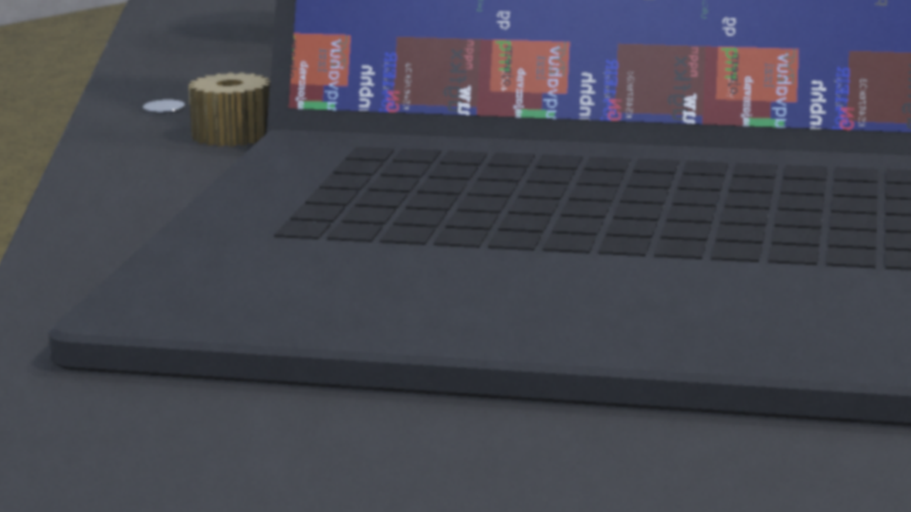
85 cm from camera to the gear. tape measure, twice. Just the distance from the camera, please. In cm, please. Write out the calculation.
Distance = 85.0 cm (given)
Answer: 85.0 cm
